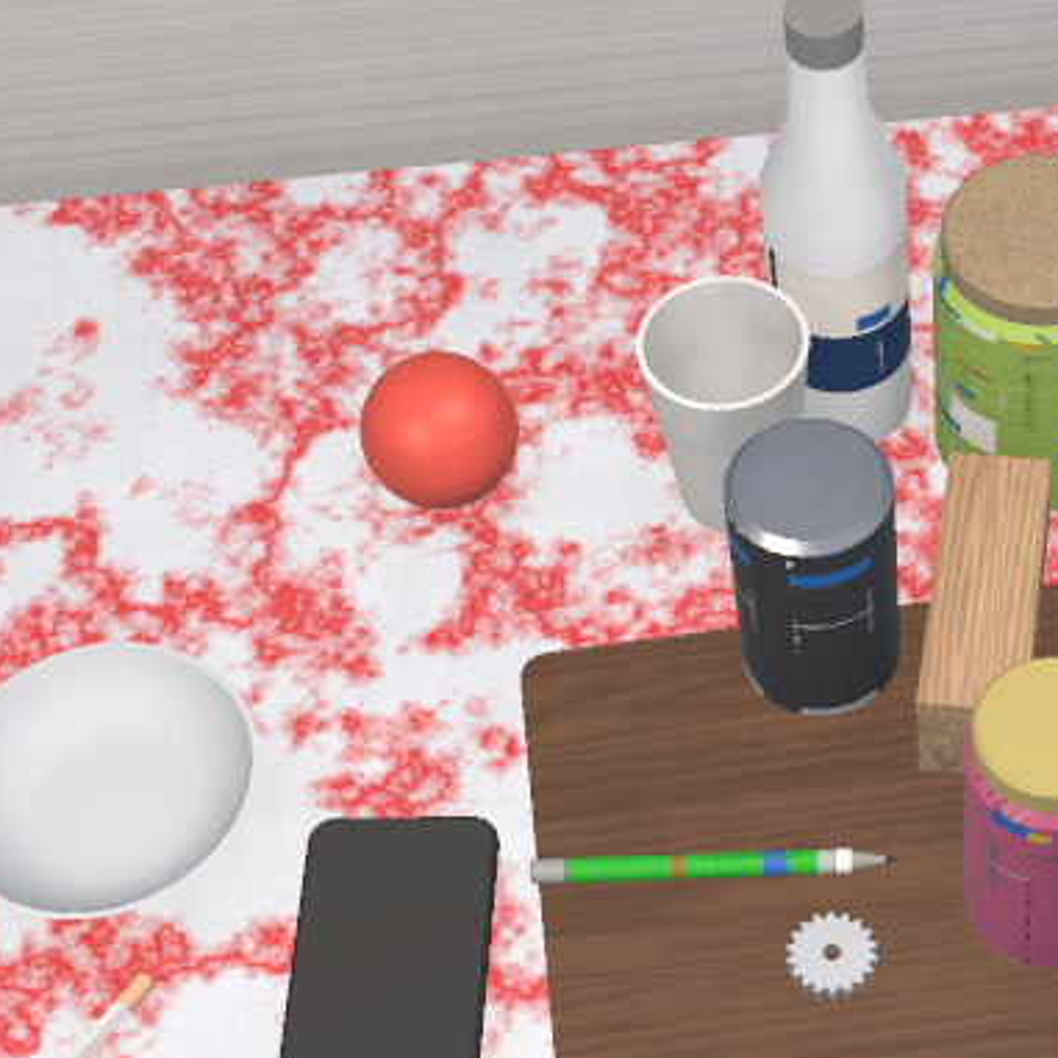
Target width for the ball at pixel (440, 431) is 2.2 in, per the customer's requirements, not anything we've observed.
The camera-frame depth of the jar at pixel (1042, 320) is 42.6 in.
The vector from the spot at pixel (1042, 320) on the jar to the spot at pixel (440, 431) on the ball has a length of 10.2 in.
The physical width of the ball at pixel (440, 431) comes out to 2.6 in.
